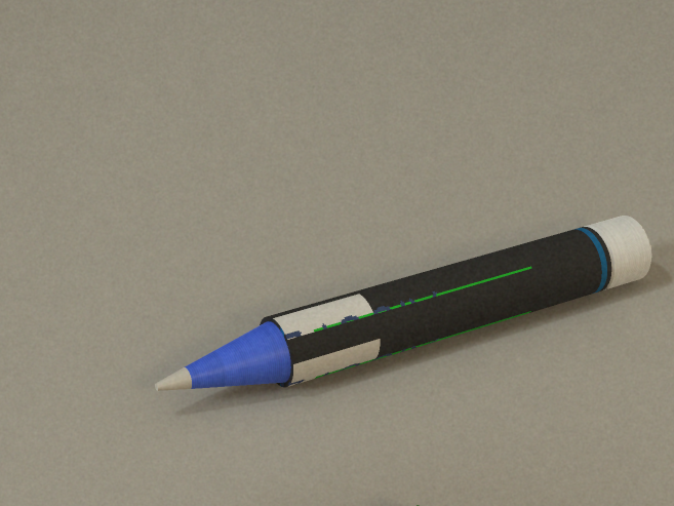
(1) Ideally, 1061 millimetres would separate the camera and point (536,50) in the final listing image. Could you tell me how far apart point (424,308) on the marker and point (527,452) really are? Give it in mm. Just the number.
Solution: 49
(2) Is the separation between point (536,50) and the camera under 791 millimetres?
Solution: Yes
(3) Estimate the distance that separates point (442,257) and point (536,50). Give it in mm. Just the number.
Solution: 150
